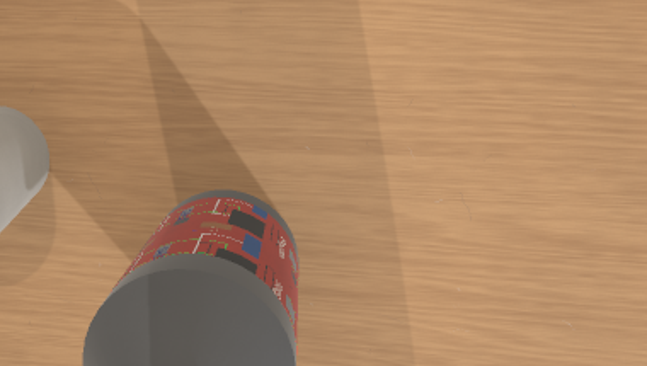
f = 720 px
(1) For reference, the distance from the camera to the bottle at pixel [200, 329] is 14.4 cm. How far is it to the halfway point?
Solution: 7.2 cm
